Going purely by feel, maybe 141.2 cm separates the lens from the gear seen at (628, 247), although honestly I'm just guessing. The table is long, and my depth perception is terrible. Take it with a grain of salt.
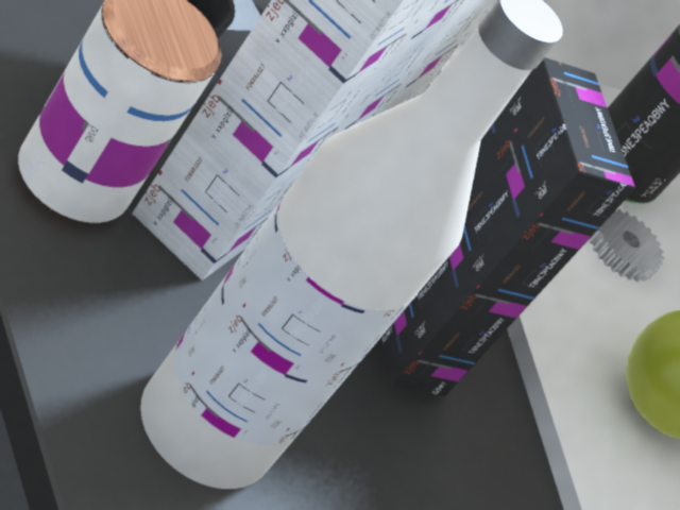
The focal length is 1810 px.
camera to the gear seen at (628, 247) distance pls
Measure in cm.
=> approximately 117.6 cm
